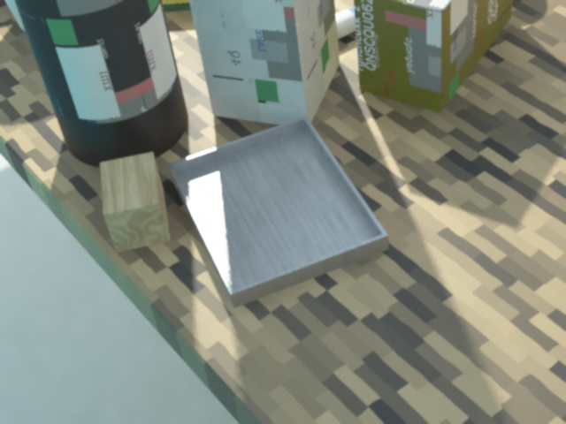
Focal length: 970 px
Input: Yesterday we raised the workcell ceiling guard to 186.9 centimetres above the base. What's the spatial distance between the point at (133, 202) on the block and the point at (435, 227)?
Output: Around 18.1 centimetres
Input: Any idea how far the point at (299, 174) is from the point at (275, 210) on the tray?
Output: Around 3.5 centimetres
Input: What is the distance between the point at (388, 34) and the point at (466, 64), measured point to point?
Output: Around 7 centimetres
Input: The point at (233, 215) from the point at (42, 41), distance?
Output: Around 15.7 centimetres
